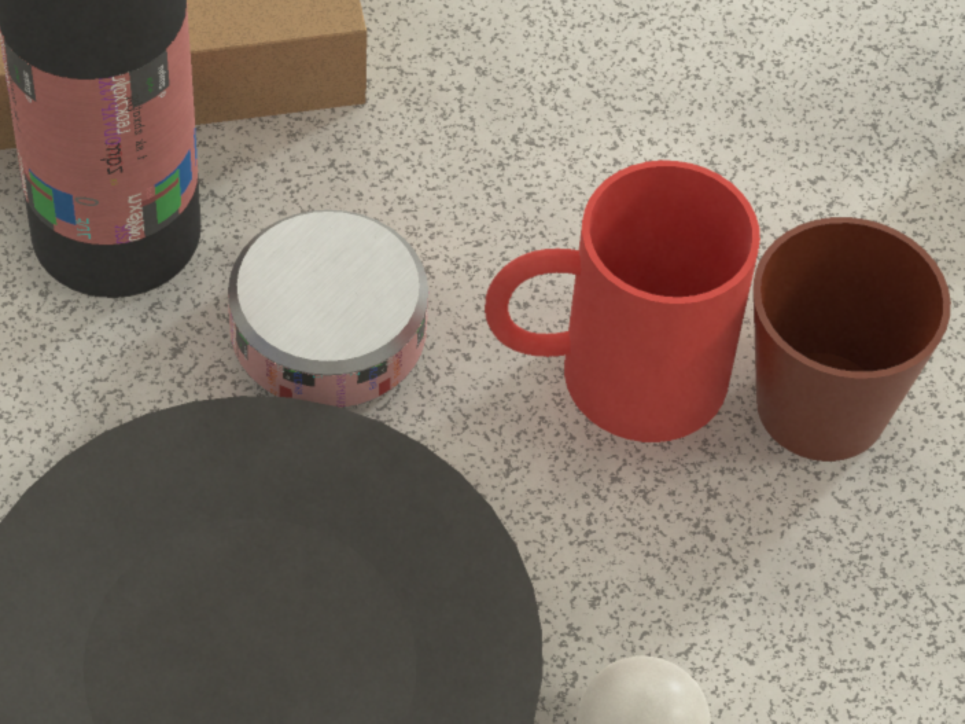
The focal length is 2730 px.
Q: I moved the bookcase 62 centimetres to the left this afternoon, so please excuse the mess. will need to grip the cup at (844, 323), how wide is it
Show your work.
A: Depth: about 108.9 cm
Edge pixels: (755, 341), (942, 335)
Apparent size = sqrt((942 - 755)^2 + (341 - 335)^2) = 187 px
Real size = depth * apparent size / focal length = 108.9 * 187 / 2730 = 7.5 cm
